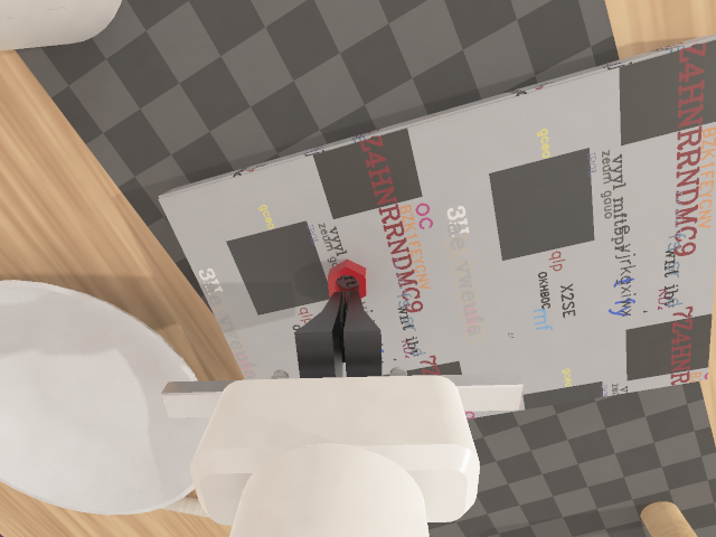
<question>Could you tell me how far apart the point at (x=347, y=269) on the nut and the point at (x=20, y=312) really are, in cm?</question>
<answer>17.1 centimeters</answer>
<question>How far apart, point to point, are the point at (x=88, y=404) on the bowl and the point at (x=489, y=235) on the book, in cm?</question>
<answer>24 centimeters</answer>
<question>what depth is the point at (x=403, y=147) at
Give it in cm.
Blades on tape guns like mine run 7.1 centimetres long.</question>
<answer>15.8 centimeters</answer>
